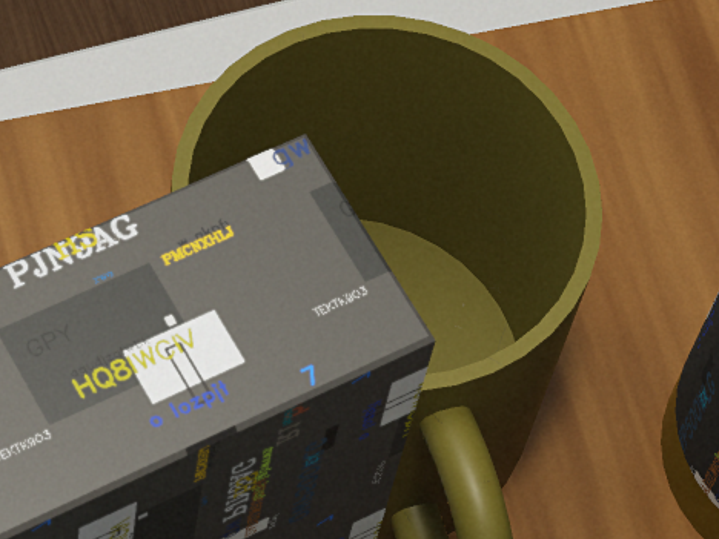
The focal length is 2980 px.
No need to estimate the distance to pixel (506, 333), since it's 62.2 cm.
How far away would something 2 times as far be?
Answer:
It works out to 124.4 cm.
